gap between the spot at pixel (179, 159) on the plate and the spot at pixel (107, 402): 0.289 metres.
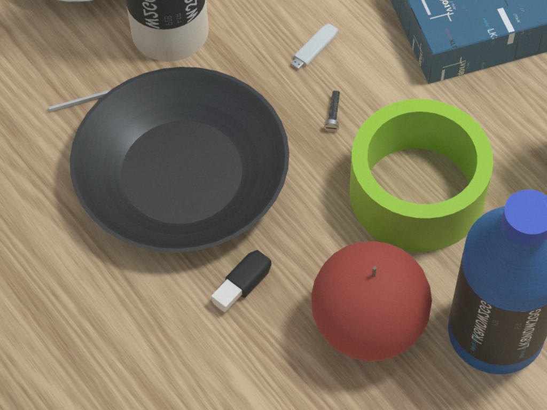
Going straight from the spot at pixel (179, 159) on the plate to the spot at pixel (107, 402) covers 0.289 metres.
